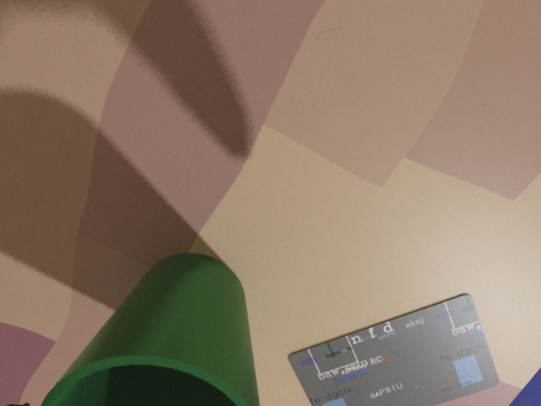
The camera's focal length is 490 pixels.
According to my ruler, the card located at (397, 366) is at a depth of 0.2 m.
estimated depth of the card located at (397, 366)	0.2 m
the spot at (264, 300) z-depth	0.19 m
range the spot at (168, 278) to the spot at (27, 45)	0.09 m
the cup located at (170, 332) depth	0.13 m
